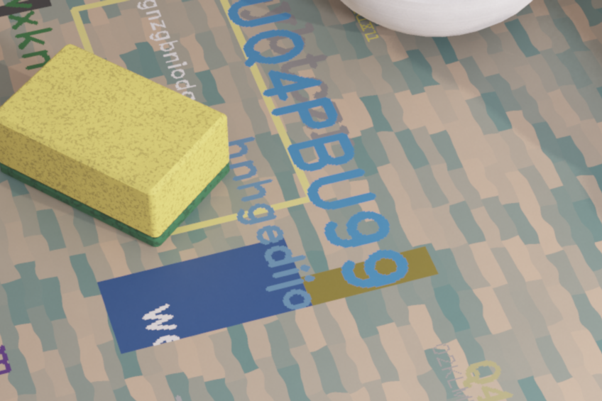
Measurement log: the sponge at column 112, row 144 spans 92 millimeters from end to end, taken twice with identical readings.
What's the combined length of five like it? 460 millimeters
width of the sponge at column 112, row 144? roughly 62 millimeters
